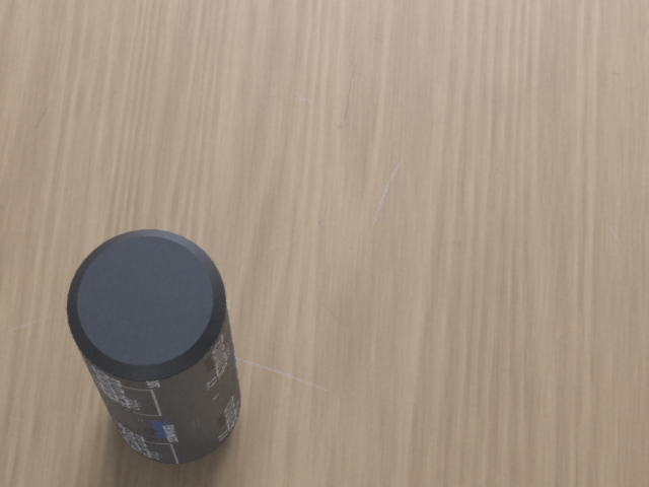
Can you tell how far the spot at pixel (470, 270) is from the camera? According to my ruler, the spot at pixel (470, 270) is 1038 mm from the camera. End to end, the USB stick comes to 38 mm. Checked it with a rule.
No need to estimate: it's 1038 mm.
